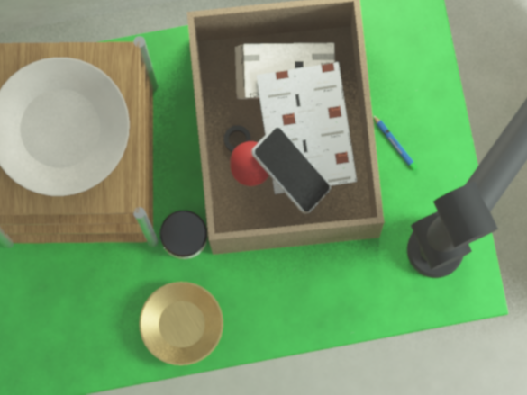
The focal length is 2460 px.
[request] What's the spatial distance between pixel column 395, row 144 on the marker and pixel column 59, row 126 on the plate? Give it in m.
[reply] 0.7
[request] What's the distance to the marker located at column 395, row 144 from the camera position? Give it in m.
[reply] 4.43
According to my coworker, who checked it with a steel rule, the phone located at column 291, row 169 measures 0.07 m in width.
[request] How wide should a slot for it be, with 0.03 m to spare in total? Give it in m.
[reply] 0.1
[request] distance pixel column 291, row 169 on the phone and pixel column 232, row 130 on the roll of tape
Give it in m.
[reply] 0.22
